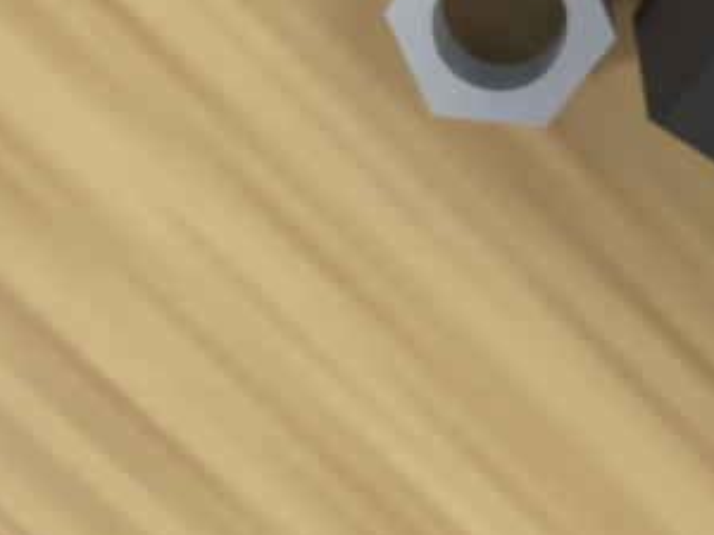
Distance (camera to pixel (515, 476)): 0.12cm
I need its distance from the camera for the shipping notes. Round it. It looks closer to 13cm, so I'd double-check that 0.12cm.
